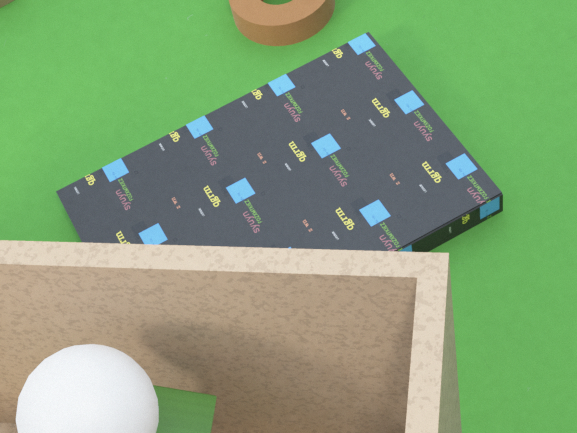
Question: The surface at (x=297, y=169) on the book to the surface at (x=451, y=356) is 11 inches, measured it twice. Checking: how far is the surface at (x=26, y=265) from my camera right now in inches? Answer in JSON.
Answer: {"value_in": 23.1}

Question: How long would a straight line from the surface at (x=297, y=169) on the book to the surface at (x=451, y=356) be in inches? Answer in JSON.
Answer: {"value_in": 11}

